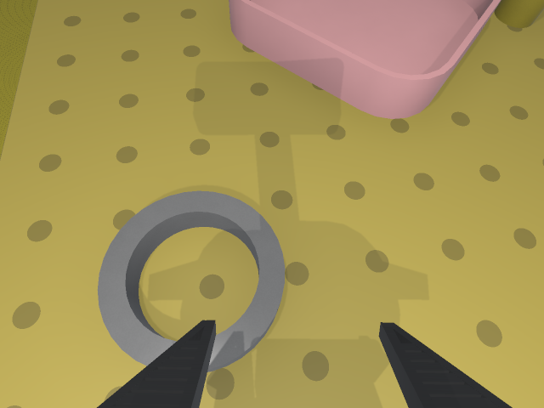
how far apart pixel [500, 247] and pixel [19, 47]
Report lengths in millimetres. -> 1713mm.
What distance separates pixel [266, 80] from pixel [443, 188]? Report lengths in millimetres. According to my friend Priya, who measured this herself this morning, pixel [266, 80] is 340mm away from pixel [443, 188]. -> 340mm.
